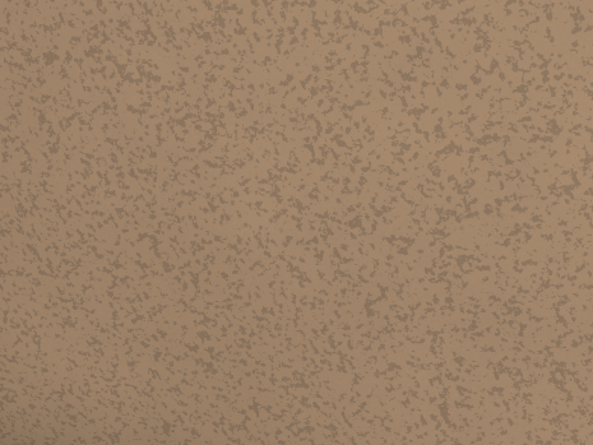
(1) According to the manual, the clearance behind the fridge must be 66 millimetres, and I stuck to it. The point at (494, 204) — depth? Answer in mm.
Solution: 255
